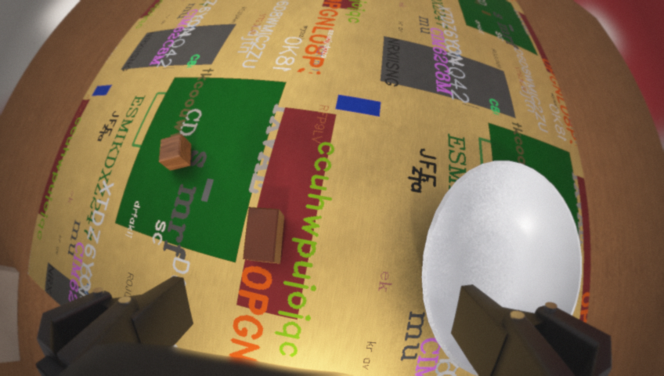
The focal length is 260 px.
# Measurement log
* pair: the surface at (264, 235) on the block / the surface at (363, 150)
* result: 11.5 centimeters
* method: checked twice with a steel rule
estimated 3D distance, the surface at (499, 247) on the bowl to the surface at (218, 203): 25.8 centimeters
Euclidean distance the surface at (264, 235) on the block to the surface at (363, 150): 11.5 centimeters
